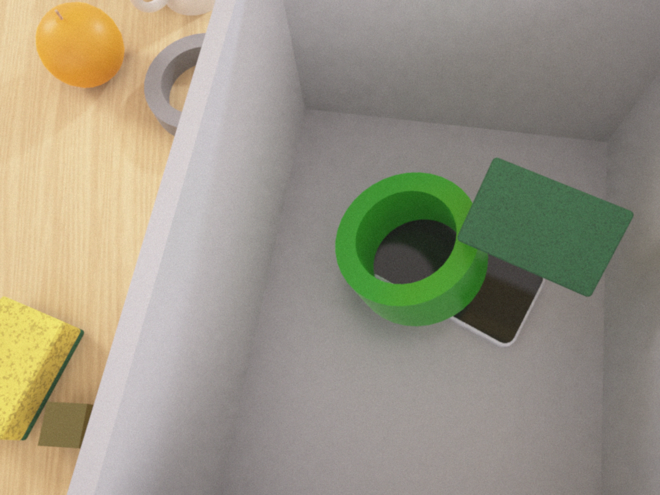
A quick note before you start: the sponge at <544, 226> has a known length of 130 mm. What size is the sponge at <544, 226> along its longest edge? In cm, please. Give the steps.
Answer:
Real span ~ 13.0 cm (as stated)
No estimate is needed, so the answer is 13.0 cm.
